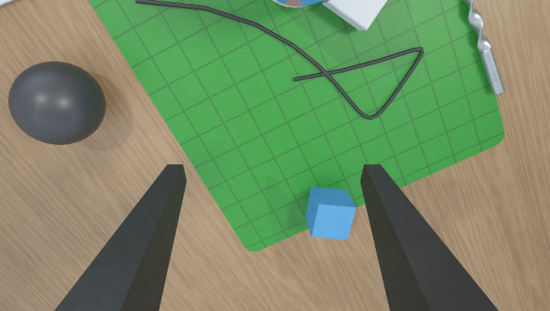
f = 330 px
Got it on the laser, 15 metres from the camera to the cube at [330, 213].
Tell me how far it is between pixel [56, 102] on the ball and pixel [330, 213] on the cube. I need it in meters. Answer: Somewhere around 0.222 metres.
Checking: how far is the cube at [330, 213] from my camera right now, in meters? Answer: It looks closer to 0.285 metres, so I'd double-check that 15 metres.
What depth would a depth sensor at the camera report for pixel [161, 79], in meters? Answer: I'd say 0.262 metres.
